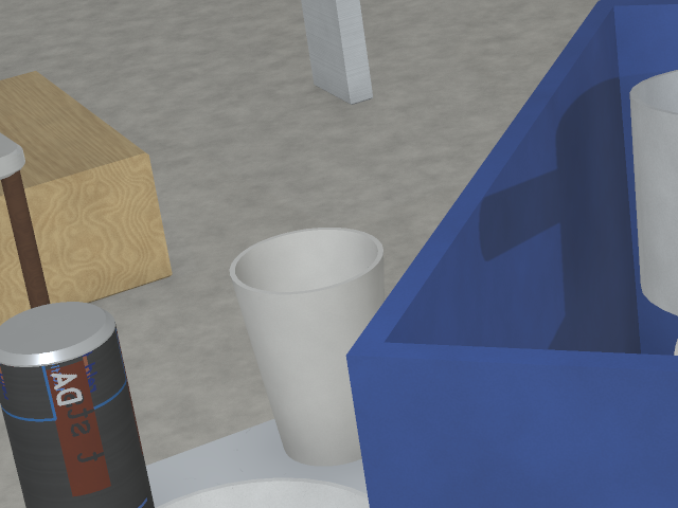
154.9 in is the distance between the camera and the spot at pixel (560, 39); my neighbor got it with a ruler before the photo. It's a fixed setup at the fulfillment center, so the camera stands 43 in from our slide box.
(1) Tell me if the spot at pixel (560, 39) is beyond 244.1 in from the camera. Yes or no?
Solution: no
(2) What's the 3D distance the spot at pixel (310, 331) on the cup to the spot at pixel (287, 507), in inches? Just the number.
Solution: 3.9
